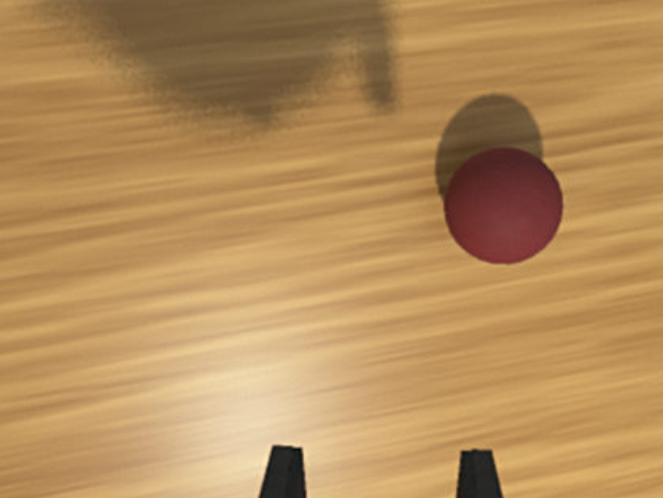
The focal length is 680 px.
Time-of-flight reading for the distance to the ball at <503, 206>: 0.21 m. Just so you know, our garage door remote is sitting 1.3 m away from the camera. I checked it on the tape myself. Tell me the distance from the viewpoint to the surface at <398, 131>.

0.24 m

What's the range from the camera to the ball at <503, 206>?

0.21 m

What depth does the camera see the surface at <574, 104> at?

0.25 m

